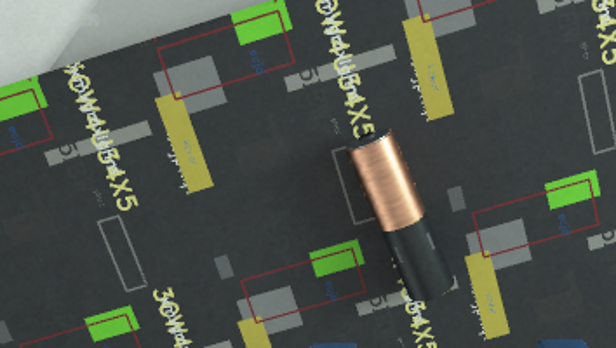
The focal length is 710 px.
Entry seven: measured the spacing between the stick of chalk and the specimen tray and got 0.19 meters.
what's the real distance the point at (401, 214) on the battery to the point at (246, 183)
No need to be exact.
Approximately 0.05 meters.

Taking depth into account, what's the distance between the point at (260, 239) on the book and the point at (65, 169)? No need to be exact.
Approximately 0.06 meters.

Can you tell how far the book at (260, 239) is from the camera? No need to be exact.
Approximately 0.21 meters.

